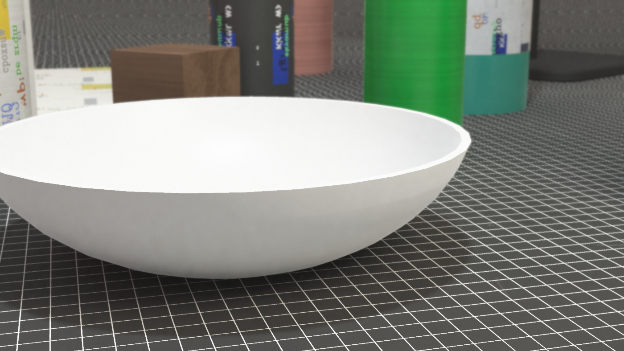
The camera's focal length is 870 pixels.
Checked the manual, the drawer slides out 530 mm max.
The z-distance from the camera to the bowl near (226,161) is 371 mm.
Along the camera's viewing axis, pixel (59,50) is 1030 mm out.
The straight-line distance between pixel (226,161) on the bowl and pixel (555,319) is 170 mm.
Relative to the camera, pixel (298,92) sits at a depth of 686 mm.
